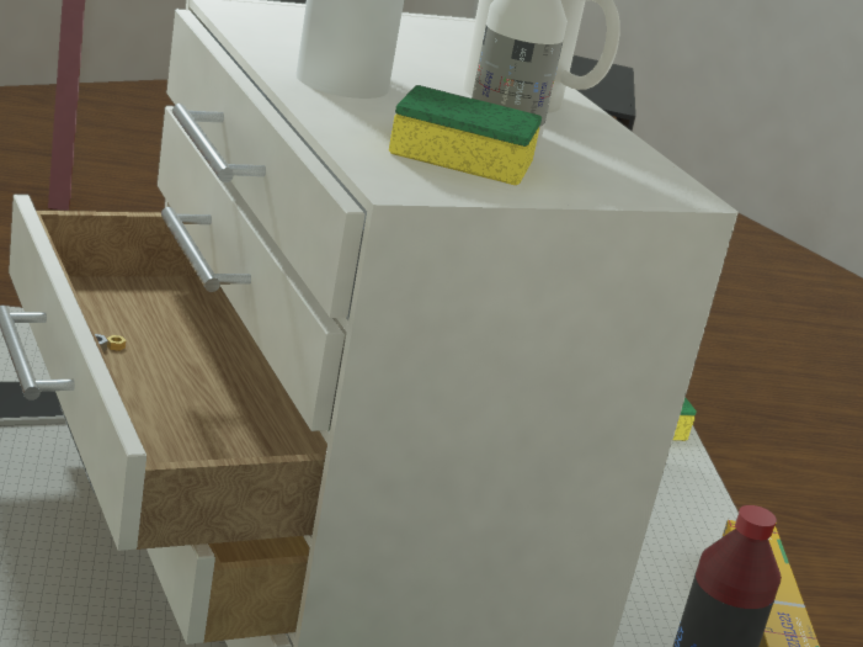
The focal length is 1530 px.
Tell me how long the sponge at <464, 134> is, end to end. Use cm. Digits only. 9.3
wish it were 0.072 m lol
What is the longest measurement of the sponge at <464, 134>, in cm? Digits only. 9.3
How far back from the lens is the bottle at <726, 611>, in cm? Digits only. 120.9
